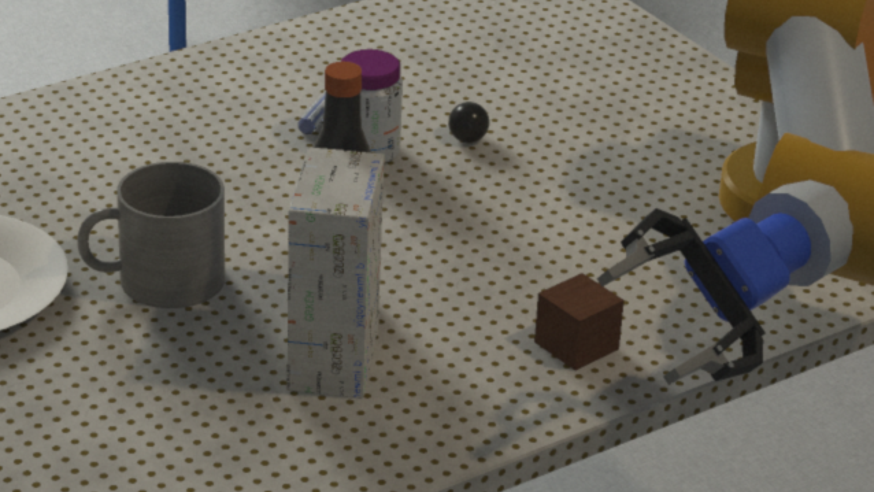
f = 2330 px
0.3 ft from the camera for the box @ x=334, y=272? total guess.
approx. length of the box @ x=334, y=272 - 0.7 ft.
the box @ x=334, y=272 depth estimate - 6 ft.
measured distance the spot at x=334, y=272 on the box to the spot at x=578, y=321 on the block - 0.7 ft.
